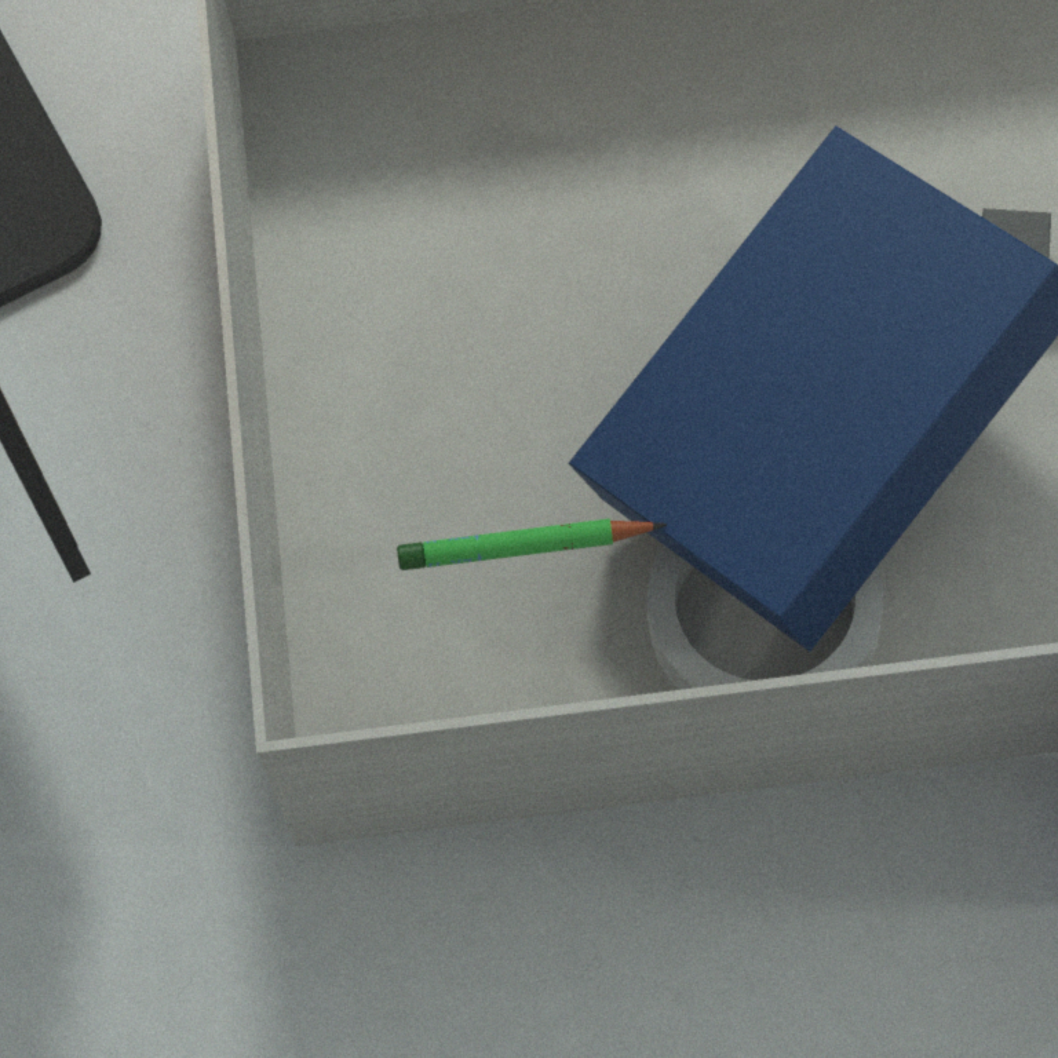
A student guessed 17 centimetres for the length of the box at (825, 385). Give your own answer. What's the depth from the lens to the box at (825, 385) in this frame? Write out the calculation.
Real size ≈ 18.4 cm
Edges: (686, 560), (963, 207)
Size in the image = √((963 - 686)² + (560 - 207)²) = 449 px
Focal length ≈ 3050 px
Depth = focal length × real size / size in the image = 3050 × 18.4 / 449 = 125.0 cm
